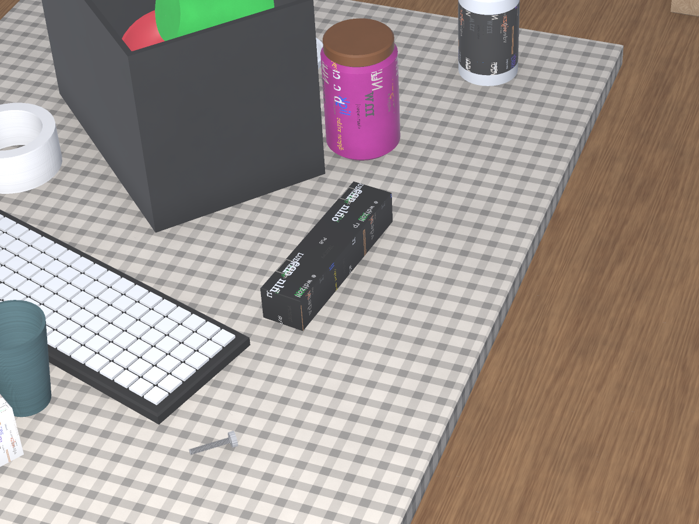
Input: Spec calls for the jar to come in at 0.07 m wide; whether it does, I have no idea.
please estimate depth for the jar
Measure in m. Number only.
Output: 1.73
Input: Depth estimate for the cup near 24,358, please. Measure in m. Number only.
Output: 1.46
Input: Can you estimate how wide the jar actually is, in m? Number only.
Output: 0.08
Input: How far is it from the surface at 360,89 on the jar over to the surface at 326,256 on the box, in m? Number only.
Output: 0.21
